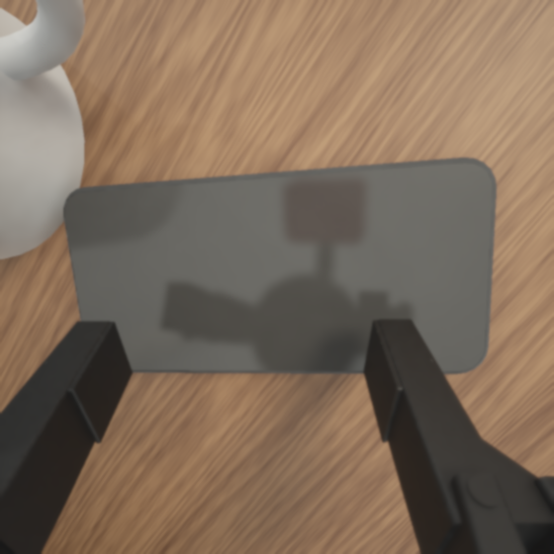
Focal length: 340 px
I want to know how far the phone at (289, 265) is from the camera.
about 11.2 cm

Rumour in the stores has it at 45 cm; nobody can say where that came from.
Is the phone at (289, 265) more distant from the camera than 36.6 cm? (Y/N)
N

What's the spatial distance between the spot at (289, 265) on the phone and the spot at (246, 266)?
about 1.4 cm

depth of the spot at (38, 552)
about 6.5 cm

